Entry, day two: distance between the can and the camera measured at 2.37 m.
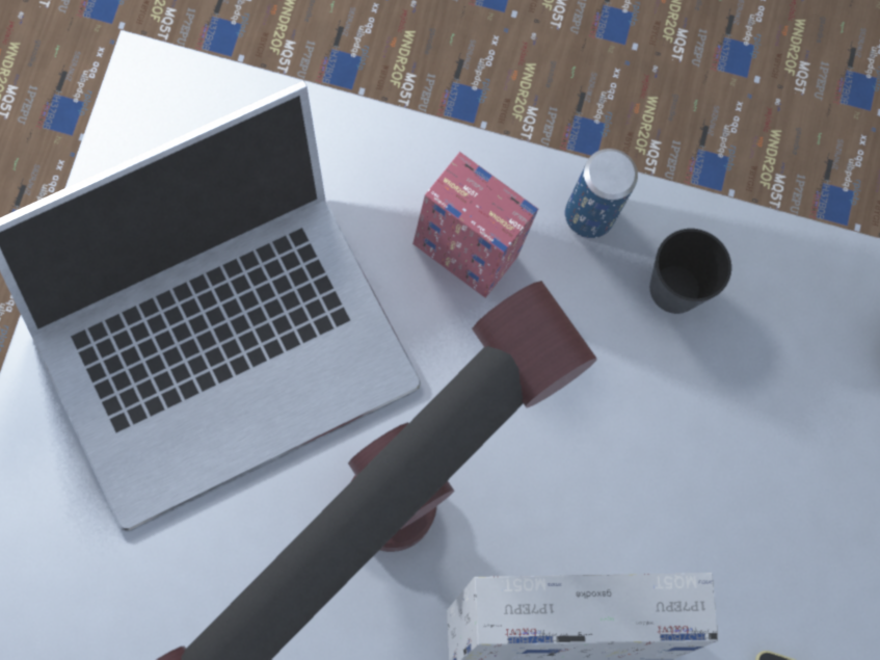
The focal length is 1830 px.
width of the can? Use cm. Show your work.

Depth = 237.0 cm (from the question)
Edge pixels: (577, 182), (624, 205)
Size in pixels = sqrt((624 - 577)^2 + (205 - 182)^2) = 52 px
Real size = depth * size in pixels / focal length = 237.0 * 52 / 1830 = 6.7 cm
